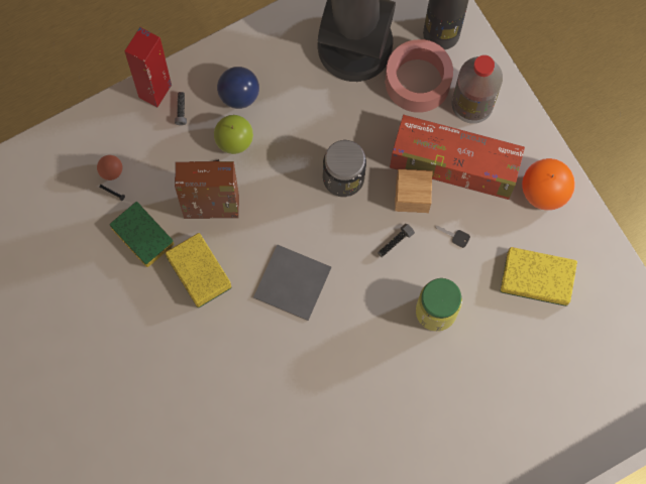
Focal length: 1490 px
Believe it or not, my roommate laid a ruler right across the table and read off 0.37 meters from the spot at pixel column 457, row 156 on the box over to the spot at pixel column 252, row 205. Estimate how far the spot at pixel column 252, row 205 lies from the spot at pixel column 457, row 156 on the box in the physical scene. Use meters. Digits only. 0.37
